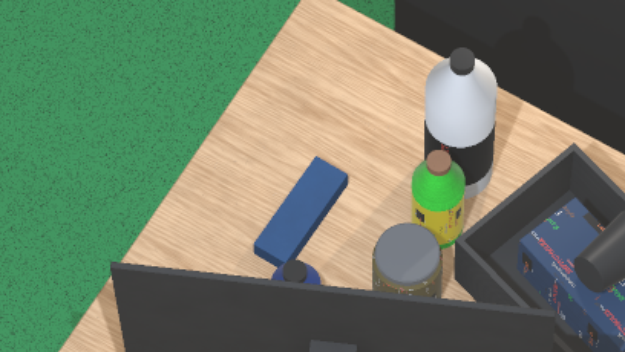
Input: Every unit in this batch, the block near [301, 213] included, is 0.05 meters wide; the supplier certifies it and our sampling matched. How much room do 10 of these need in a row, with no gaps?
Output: Going by the figure you gave, it's 0.5 meters.
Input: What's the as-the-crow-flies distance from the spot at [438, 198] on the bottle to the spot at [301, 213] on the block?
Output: It comes to 0.19 meters.
